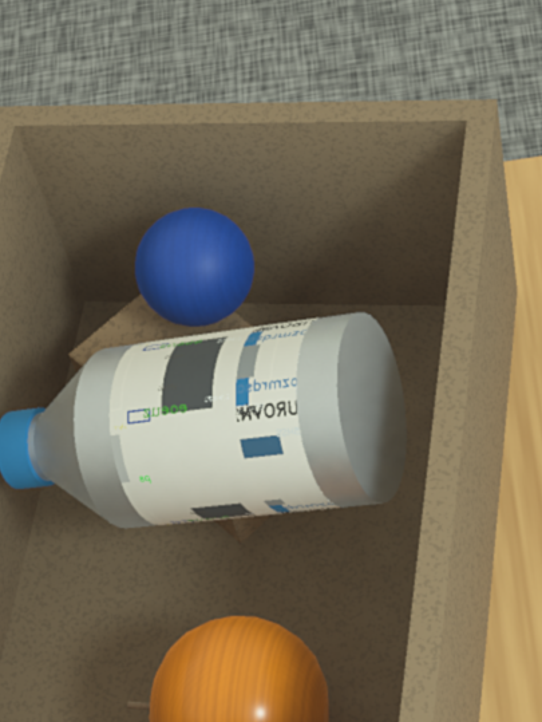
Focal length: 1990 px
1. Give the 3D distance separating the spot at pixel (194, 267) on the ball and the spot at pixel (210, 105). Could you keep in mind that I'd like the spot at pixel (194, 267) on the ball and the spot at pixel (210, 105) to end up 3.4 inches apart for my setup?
~2.5 inches
